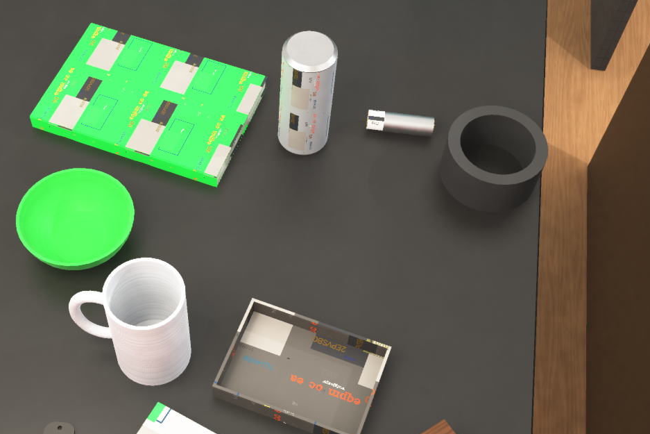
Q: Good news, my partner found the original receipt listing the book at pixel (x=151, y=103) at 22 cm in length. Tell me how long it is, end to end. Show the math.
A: Physical span = 22.0 cm (your figure)
Answer: 22.0 cm
